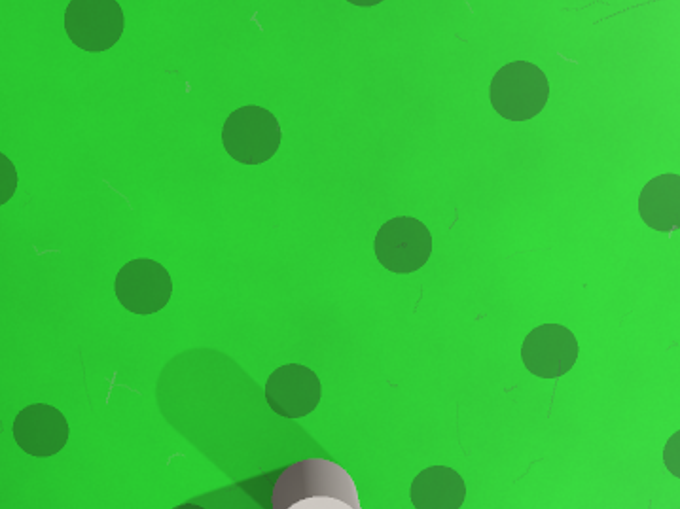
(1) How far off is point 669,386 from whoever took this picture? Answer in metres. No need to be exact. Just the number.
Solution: 0.26
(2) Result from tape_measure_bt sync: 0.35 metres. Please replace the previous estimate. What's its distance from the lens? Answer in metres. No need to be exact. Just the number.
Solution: 0.35
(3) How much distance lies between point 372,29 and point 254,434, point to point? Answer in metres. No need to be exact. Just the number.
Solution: 0.14
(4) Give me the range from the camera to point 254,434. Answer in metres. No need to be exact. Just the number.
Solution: 0.34
